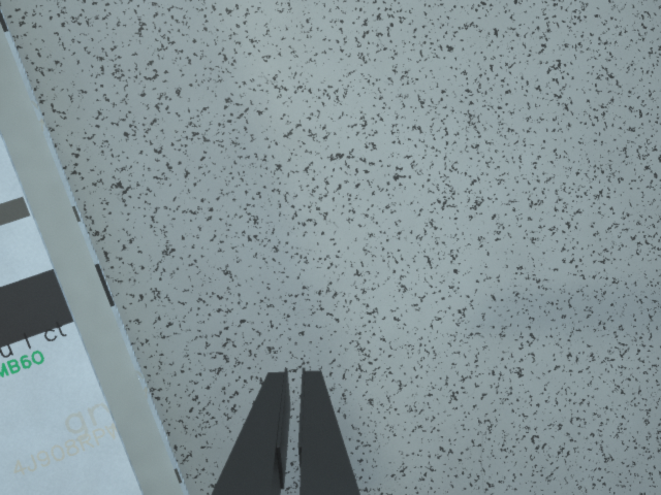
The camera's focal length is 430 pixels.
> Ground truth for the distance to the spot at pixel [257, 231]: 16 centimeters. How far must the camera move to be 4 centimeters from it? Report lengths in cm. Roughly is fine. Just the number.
12
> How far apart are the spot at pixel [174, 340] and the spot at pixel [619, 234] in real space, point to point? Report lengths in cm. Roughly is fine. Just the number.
18
